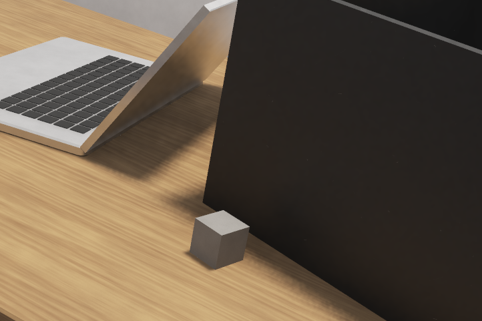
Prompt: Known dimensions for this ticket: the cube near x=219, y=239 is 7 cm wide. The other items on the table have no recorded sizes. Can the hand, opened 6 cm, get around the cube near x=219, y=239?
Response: nope

